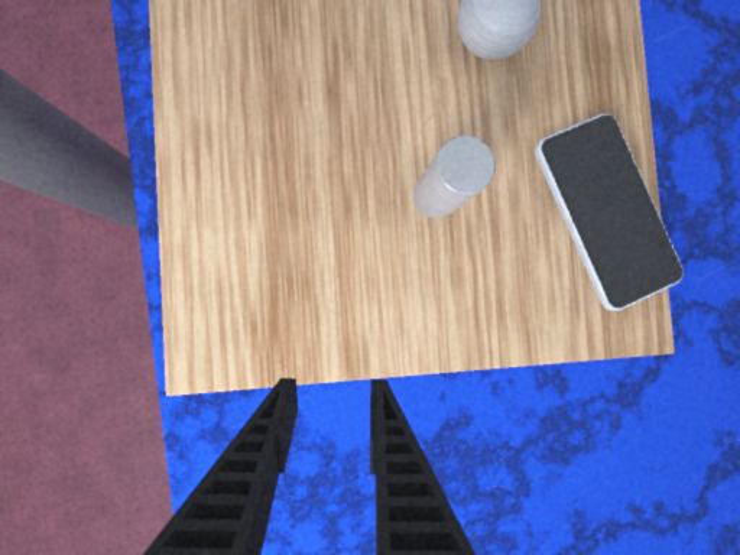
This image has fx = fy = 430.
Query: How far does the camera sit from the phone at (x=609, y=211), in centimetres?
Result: It's about 32.7 centimetres away.
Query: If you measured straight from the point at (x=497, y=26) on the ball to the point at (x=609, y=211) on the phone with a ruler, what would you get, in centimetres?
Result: Approximately 15.8 centimetres.
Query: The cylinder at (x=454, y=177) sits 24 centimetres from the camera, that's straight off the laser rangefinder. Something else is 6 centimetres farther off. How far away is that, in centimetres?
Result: It works out to 30 centimetres.
